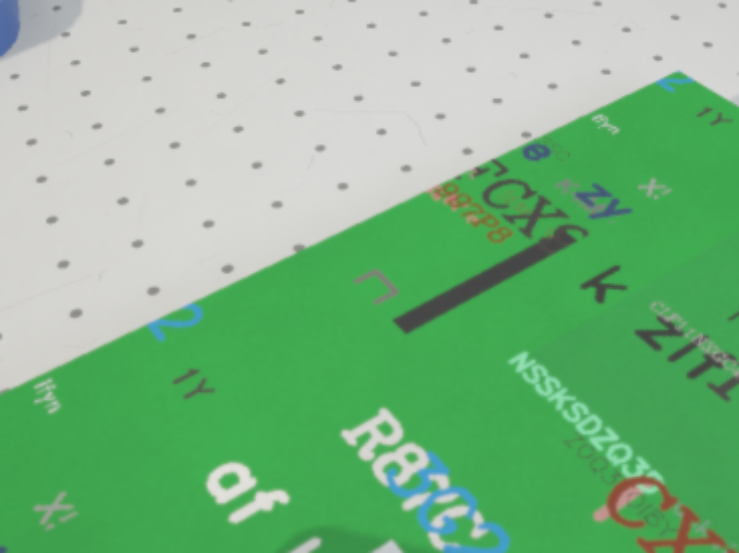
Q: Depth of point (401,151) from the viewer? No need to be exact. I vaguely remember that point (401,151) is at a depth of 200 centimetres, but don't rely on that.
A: roughly 21 centimetres
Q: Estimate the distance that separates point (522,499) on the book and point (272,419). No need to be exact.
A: roughly 4 centimetres
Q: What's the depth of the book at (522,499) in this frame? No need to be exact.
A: roughly 13 centimetres
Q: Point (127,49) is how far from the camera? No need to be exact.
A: roughly 25 centimetres
